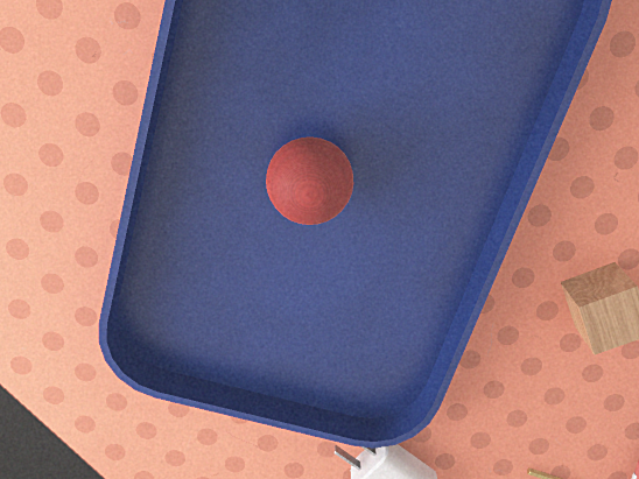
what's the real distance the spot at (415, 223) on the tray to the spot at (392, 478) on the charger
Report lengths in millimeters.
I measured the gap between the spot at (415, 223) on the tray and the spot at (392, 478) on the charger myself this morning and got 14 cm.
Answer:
140 mm
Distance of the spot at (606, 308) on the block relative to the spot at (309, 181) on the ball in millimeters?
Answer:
about 156 mm
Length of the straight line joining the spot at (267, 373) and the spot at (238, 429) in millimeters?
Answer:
about 42 mm
